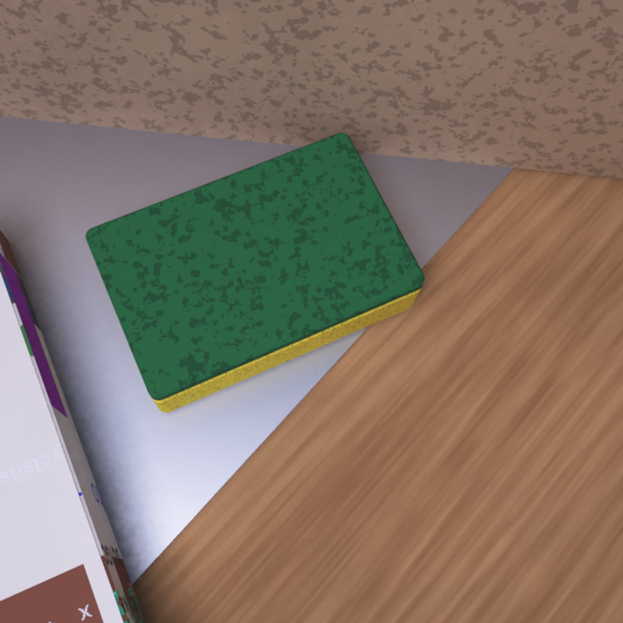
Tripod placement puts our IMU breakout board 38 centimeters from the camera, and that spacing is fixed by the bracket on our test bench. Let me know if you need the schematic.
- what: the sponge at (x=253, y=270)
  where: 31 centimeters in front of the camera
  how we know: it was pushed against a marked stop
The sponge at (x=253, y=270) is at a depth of 31 centimeters.
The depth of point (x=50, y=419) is 28.2 centimeters.
